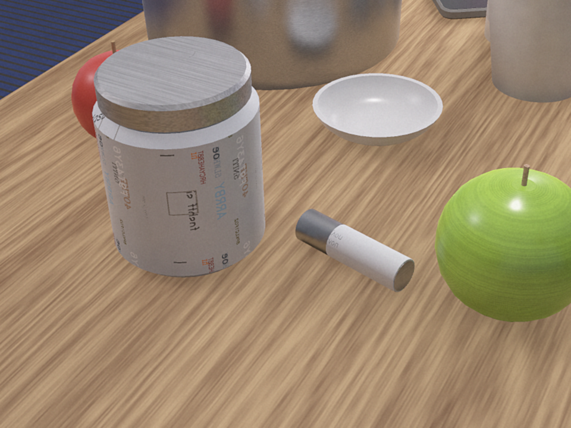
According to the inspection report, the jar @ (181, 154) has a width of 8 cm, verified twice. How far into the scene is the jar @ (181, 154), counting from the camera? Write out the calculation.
Actual size = 8.0 cm (given)
Opposite edges: (102, 169), (260, 143)
Apparent size = √((260 - 102)² + (169 - 143)²) = 160 px
Focal length ≈ 900 px
Distance from the camera = focal length · actual size / apparent size = 900 · 8.0 / 160 = 45.0 cm
